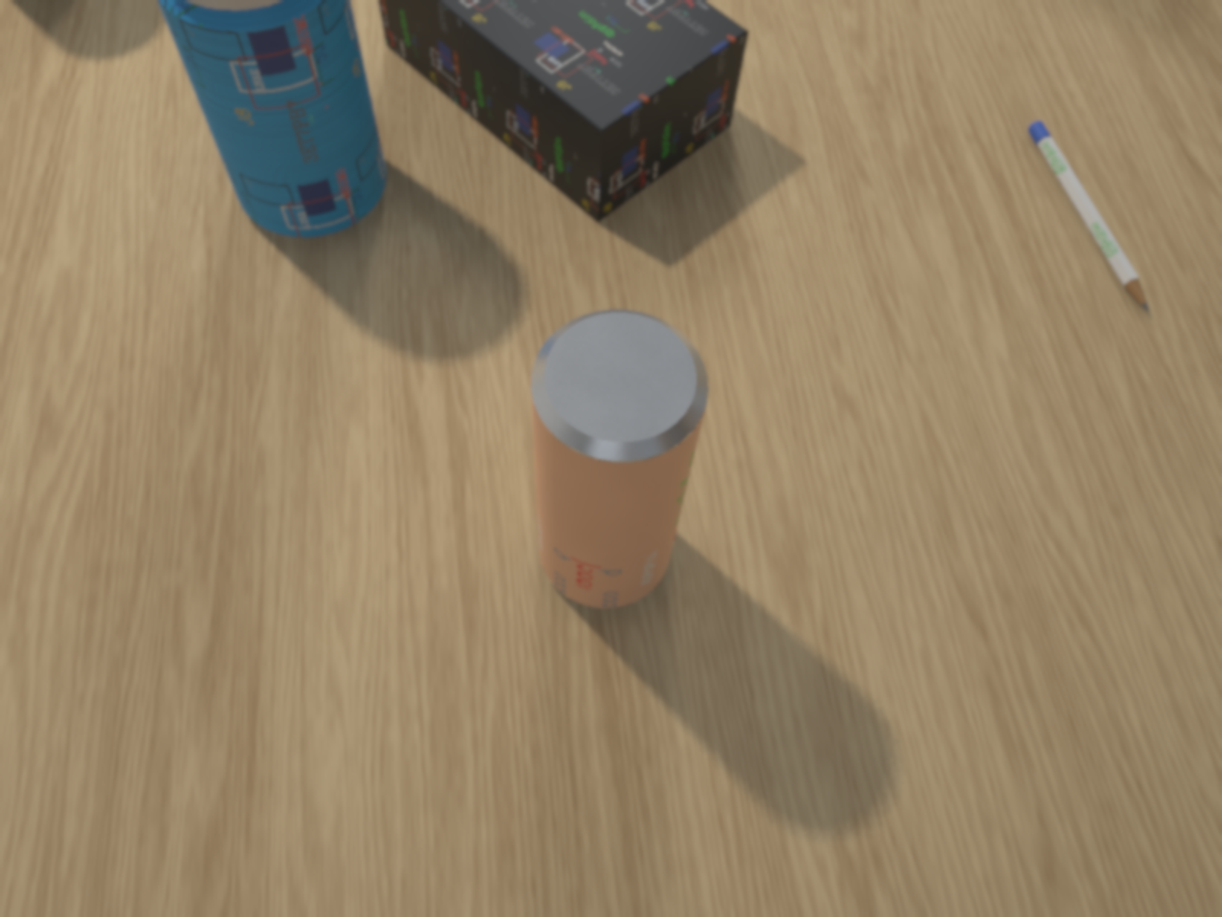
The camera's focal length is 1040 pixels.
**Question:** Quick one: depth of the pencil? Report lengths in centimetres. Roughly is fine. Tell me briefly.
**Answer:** It's roughly 51 cm from the lens.

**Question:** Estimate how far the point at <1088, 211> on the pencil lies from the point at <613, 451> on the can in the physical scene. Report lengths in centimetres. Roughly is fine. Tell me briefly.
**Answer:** roughly 34 cm

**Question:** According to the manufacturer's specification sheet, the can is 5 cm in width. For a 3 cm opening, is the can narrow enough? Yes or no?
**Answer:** No.

